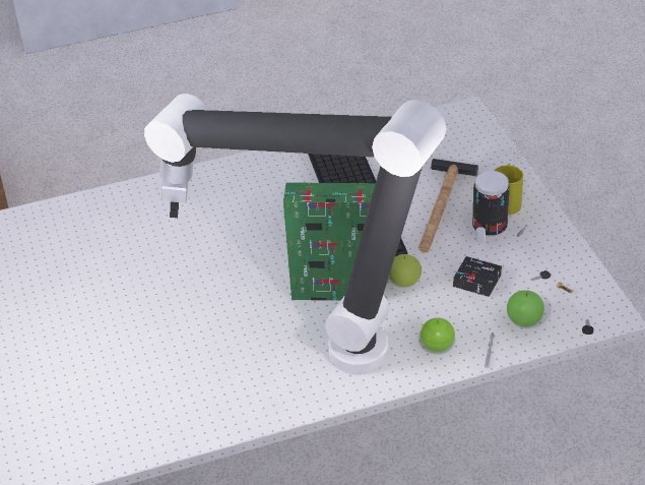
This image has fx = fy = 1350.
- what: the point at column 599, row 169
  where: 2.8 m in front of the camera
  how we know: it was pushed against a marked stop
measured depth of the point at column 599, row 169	2.8 m.
